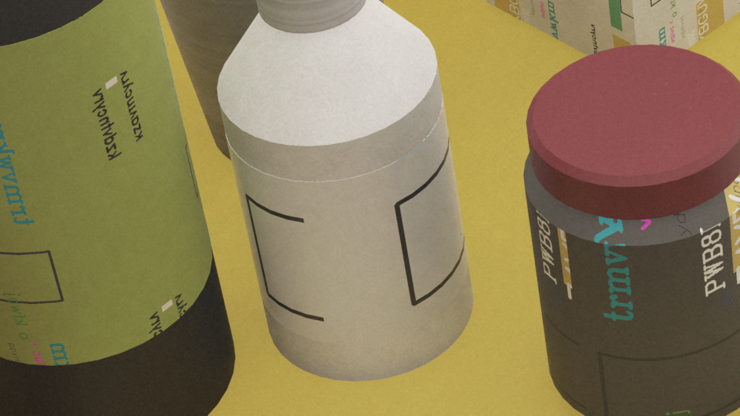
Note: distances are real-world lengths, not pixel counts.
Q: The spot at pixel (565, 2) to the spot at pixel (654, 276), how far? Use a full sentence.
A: Measured in 3D, the distance from the spot at pixel (565, 2) to the spot at pixel (654, 276) is 191 mm.
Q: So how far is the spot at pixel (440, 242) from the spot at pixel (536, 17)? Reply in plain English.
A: Straight-line distance, the spot at pixel (440, 242) to the spot at pixel (536, 17): 151 mm.
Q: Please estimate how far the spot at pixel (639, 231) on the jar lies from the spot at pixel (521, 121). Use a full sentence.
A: A string stretched from the spot at pixel (639, 231) on the jar to the spot at pixel (521, 121) would measure 169 mm.
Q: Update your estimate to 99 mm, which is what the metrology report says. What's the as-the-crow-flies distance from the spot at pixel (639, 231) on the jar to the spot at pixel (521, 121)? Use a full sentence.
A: Measured in 3D, the distance from the spot at pixel (639, 231) on the jar to the spot at pixel (521, 121) is 99 mm.
